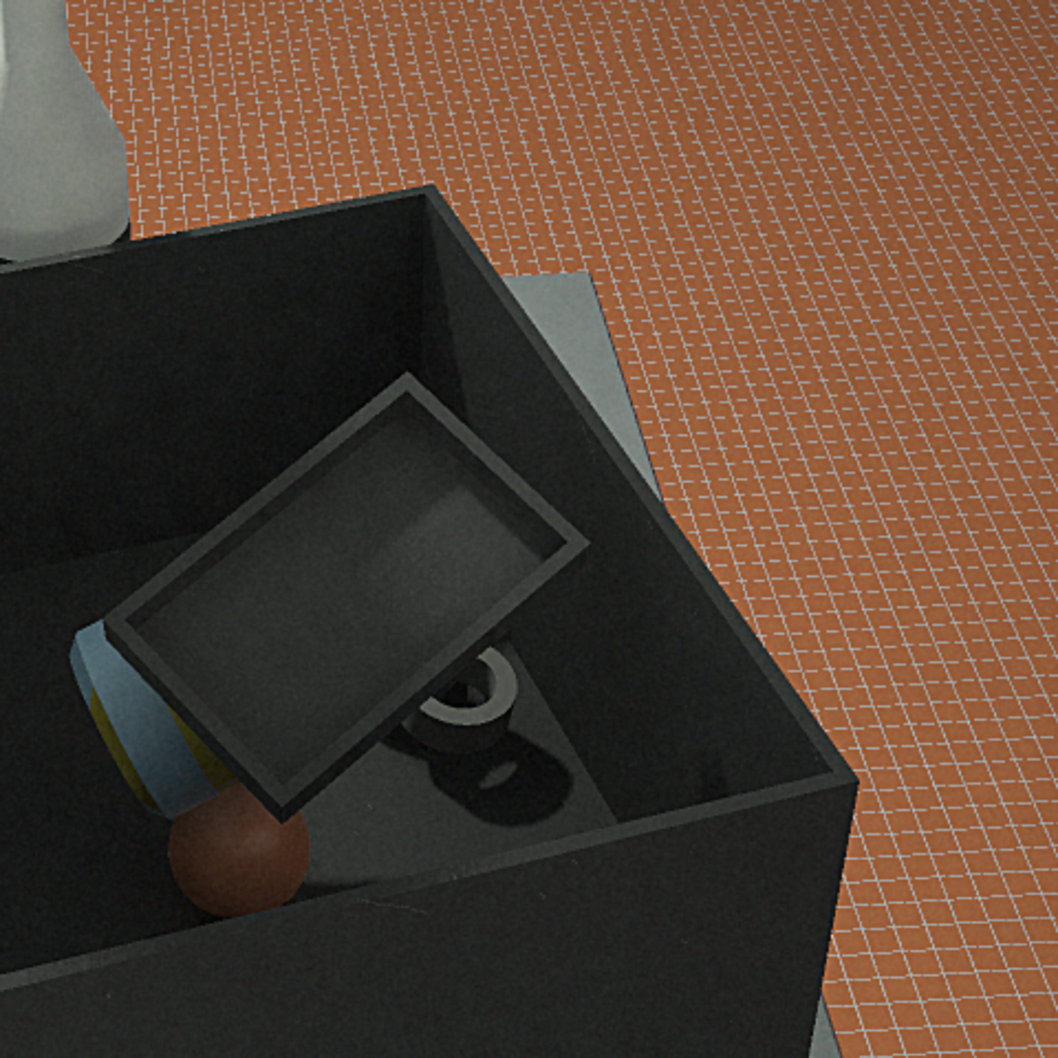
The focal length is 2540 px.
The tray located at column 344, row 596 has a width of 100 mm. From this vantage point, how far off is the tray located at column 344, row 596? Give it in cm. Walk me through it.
Real span ≈ 10.0 cm, as given
Edge pixels: (260, 489), (435, 693)
Apparent span = √((435 - 260)² + (693 - 489)²) = 269 px
Distance = focal length × real span / apparent span = 2540 × 10.0 / 269 = 94.4 cm
